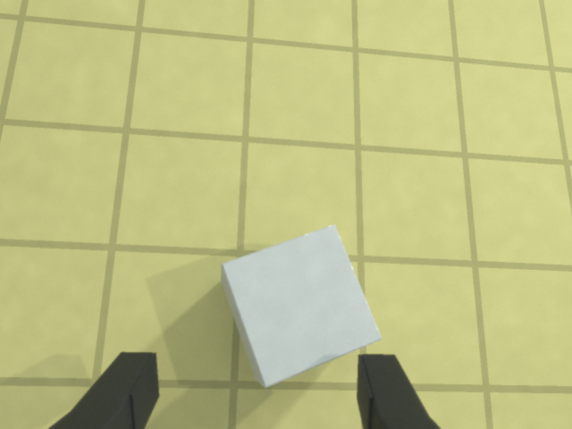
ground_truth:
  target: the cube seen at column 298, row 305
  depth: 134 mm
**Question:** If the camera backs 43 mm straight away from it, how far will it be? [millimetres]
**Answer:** 177 mm.

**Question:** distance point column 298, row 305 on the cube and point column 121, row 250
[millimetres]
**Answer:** 71 mm.

